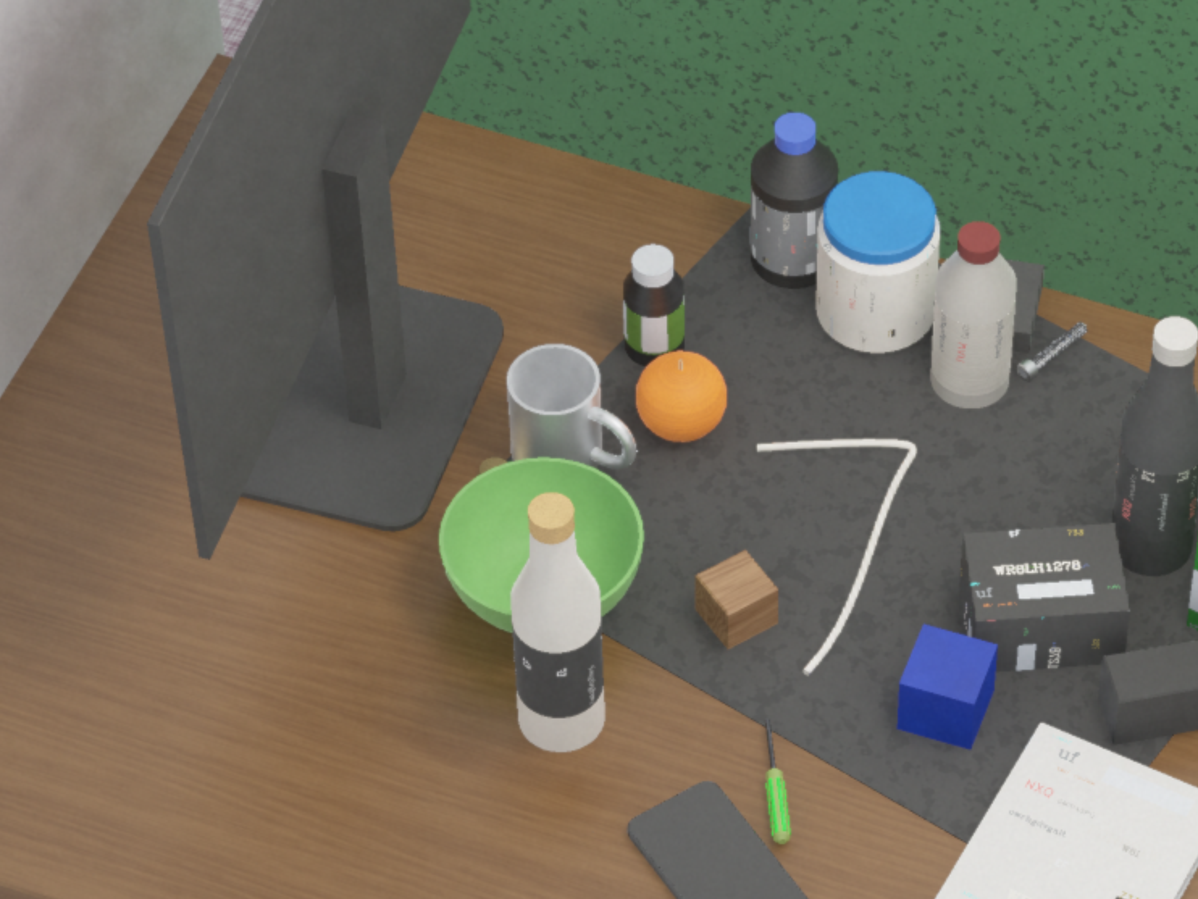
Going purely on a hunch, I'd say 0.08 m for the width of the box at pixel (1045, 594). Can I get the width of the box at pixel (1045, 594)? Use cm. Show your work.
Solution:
Depth ≈ 307.4 cm
Endpoints: (962, 604), (1126, 592)
Apparent size = √((1126 − 962)² + (604 − 592)²) = 164 px
Focal length ≈ 4430 px
True size = depth × apparent size / focal length = 307.4 × 164 / 4430 = 11.4 cm
